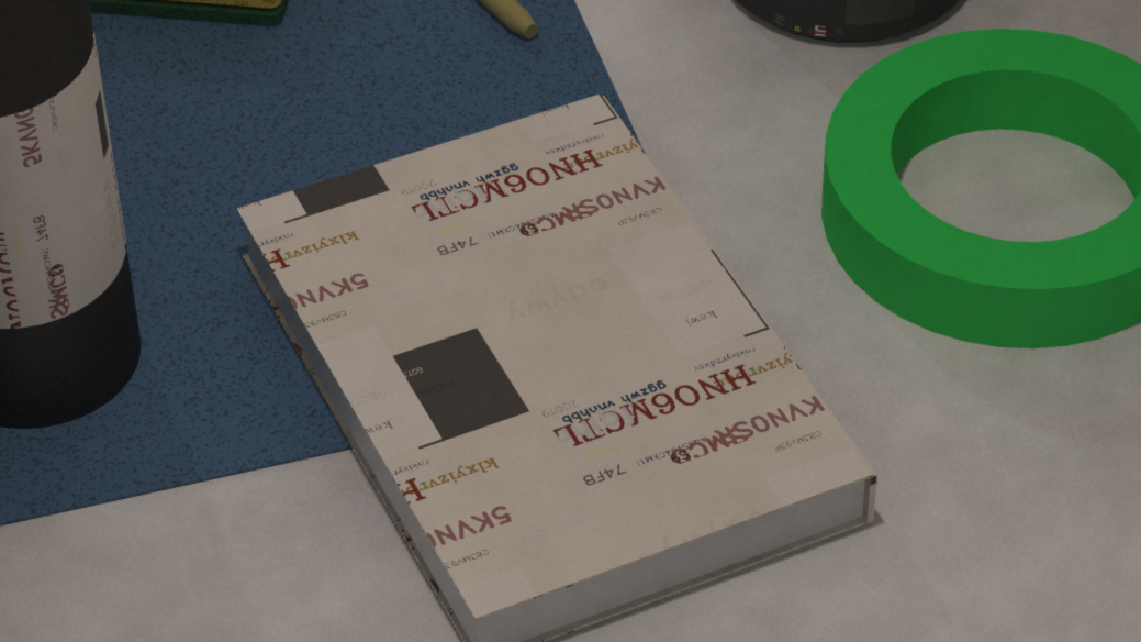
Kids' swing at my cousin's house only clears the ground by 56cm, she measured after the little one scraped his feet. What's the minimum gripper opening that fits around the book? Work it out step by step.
Depth ≈ 92.4 cm
Endpoints: (367, 472), (725, 266)
Size in the image = √((725 - 367)² + (472 - 266)²) = 413 px
Focal length ≈ 3270 px
Real size = depth · size in the image / focal length = 92.4 · 413 / 3270 = 11.7 cm
